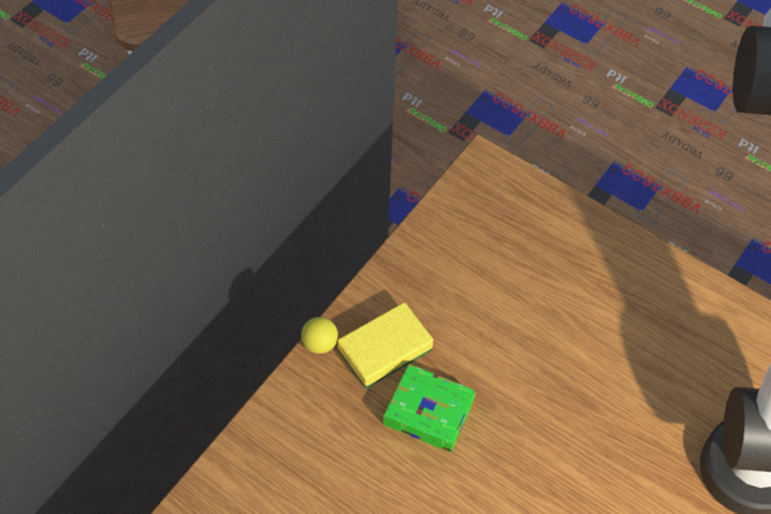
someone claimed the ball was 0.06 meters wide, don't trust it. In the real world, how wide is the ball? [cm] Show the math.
Distance from the camera ≈ 140.8 cm
Endpoints: (301, 335), (337, 335)
Size in the image = 337 - 301 = 36 px
Focal length ≈ 1210 px
True size = distance from the camera * size in the image / focal length = 140.8 * 36 / 1210 = 4.2 cm
